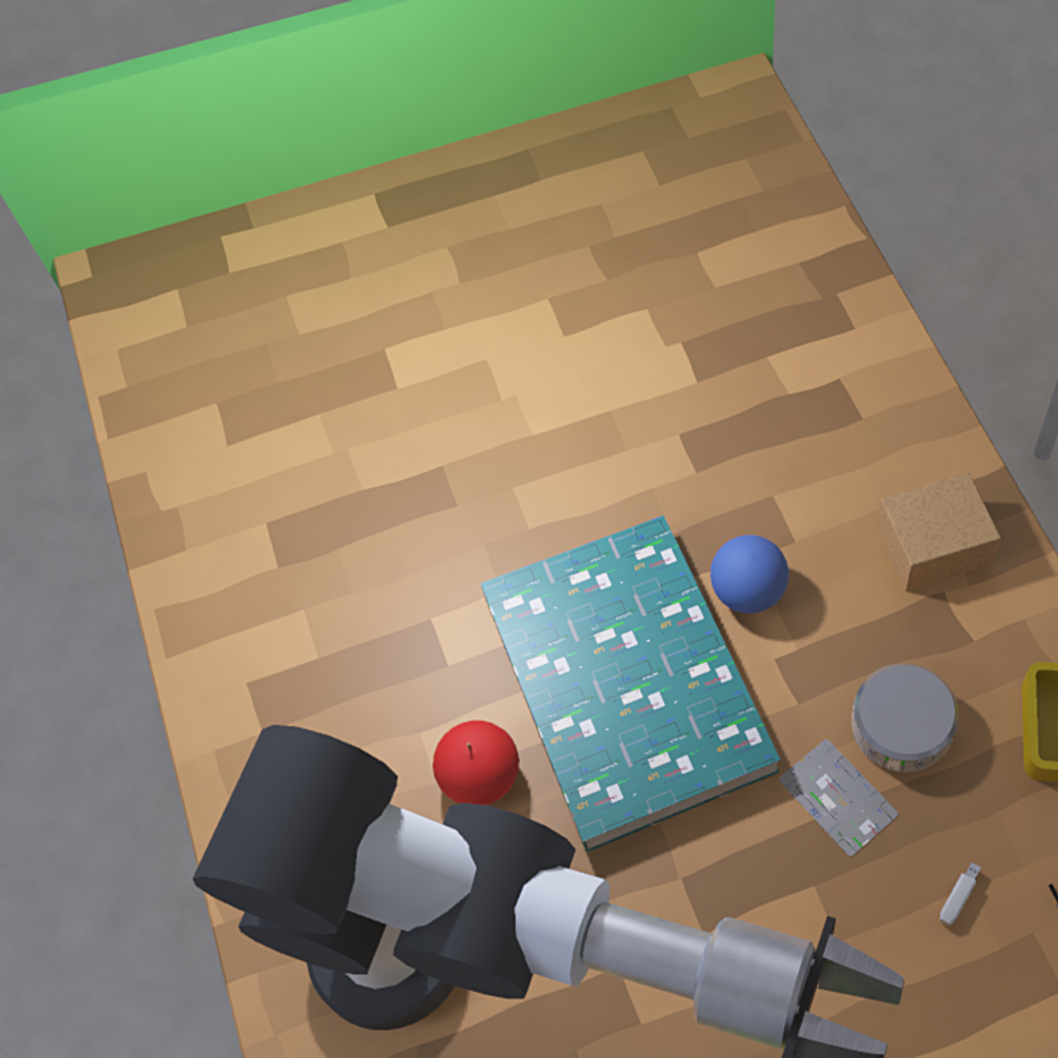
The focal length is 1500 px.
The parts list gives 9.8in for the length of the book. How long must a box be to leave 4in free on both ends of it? 17.8in.
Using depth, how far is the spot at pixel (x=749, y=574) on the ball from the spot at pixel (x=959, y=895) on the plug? About 12in.
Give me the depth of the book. About 48.3in.
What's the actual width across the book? About 6.6in.
